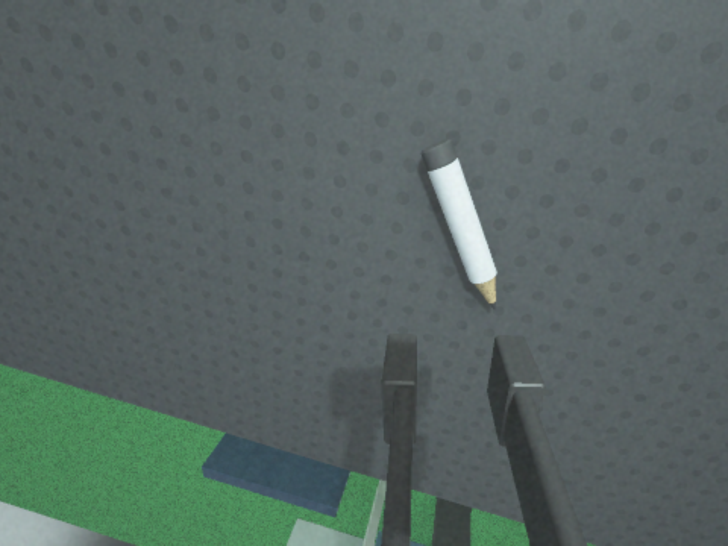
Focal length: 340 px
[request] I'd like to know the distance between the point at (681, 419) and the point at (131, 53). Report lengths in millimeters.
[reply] approximately 403mm
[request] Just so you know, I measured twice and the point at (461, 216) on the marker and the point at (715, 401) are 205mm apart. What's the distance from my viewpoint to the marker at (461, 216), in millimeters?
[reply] approximately 164mm
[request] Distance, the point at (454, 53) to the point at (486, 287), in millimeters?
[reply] approximately 113mm
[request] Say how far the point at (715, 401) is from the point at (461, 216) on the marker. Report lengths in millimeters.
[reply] 205mm
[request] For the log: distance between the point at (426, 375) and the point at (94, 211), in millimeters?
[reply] approximately 251mm
